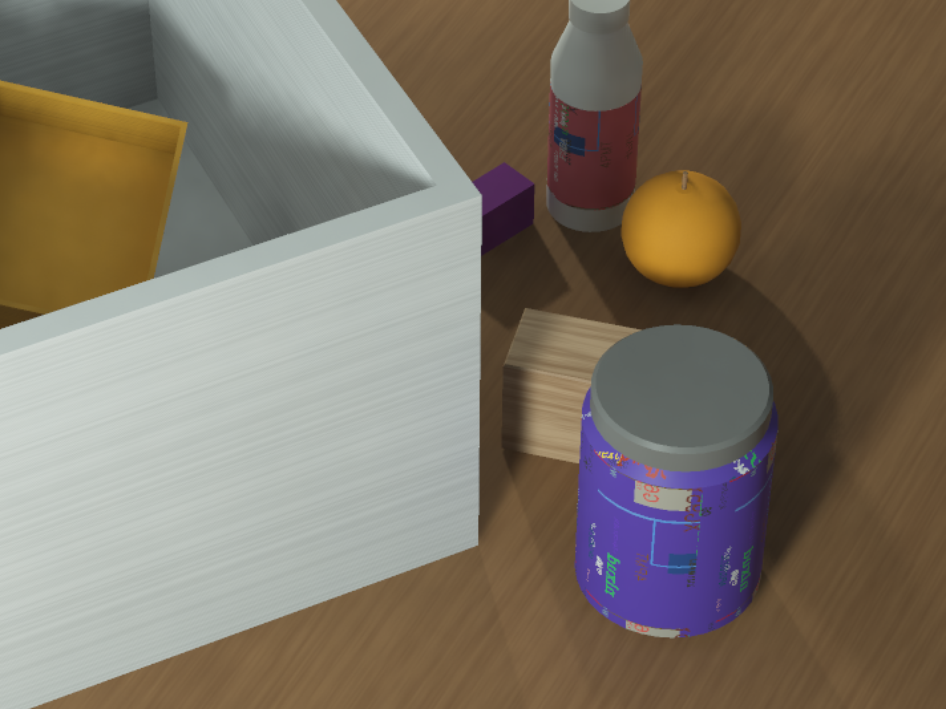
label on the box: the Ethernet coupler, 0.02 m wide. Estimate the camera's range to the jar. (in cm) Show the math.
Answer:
Physical span ≈ 8.3 cm
Edges: (580, 476), (771, 485)
Span in the image = √((771 − 580)² + (485 − 476)²) = 191 px
Focal length ≈ 2950 px
Distance = focal length × physical span ÷ span in the image = 2950 × 8.3 ÷ 191 = 128.2 cm
